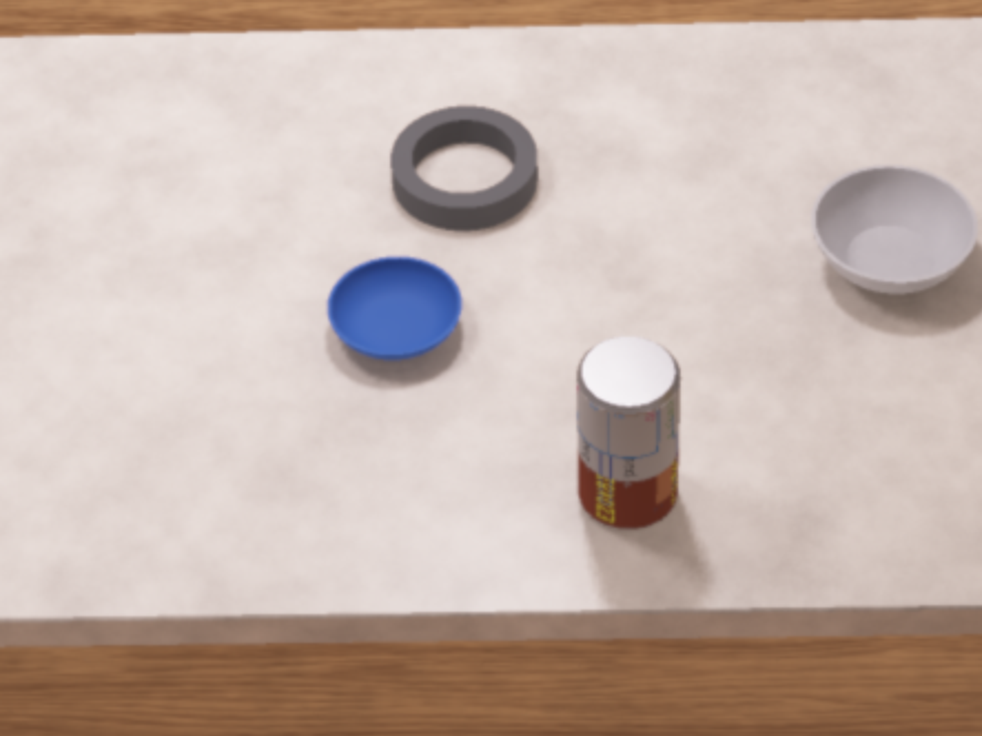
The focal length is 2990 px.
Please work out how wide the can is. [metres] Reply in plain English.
For the can, the width is 0.06 m.
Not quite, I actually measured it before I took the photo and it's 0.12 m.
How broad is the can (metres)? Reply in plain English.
In reality, the can is 0.12 m wide.
